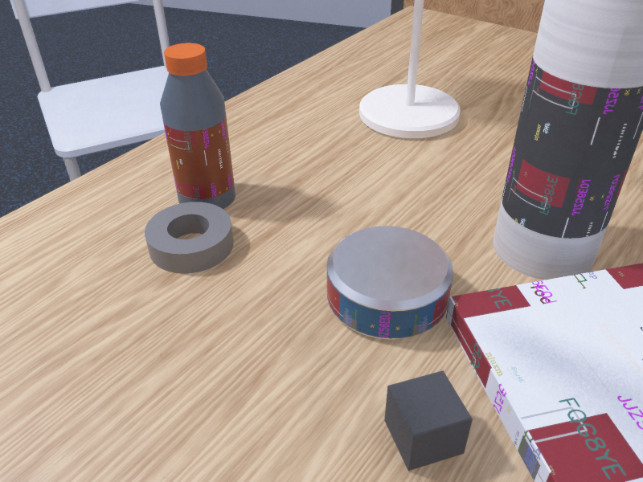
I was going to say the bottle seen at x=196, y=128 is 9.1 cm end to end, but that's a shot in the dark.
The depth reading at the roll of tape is 44.1 cm.
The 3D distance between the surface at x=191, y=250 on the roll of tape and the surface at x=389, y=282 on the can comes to 15 cm.
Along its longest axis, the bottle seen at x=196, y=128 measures 12.5 cm.
